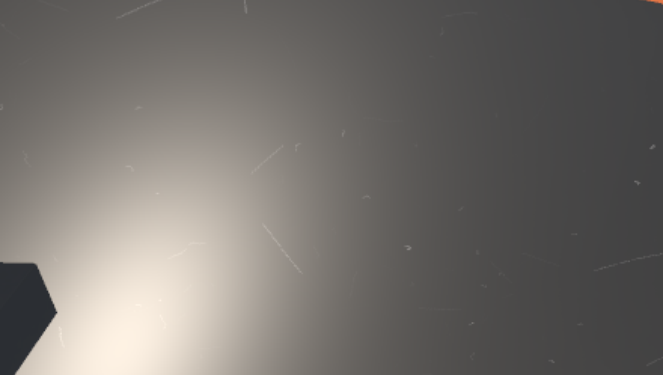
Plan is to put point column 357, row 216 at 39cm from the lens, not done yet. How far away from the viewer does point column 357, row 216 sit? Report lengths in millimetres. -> around 291 mm
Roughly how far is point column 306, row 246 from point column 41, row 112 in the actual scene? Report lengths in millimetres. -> around 123 mm
